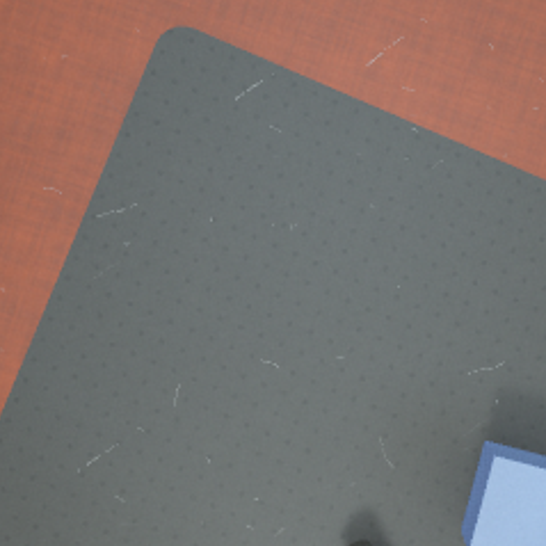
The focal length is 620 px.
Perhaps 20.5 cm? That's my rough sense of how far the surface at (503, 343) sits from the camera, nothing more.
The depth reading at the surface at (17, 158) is 29.1 cm.
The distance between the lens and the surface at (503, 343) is 25.5 cm.
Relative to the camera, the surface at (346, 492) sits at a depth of 26.8 cm.
